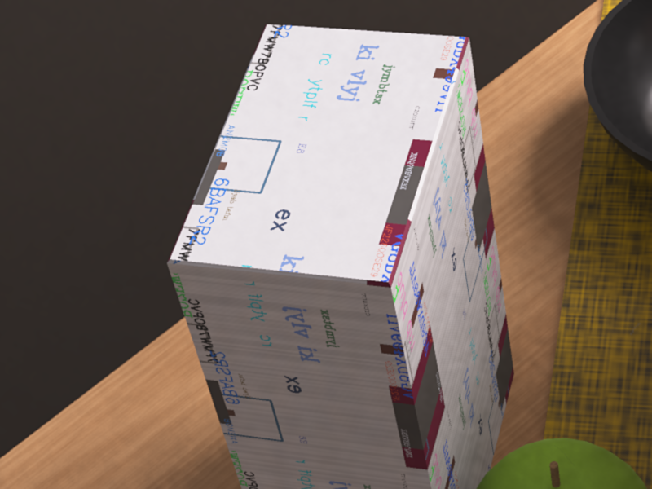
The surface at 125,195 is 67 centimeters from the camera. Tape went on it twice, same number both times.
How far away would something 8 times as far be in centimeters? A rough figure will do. 536 centimeters
